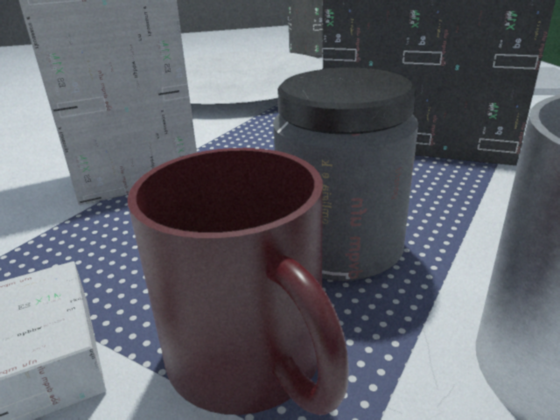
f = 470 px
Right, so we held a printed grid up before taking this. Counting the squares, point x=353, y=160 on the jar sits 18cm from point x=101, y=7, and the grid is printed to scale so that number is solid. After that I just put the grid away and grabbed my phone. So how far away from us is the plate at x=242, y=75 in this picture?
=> The depth is 58.9cm.
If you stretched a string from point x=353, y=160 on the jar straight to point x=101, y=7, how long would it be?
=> No need to estimate: it's 18cm.
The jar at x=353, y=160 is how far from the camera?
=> Depth: 20cm.
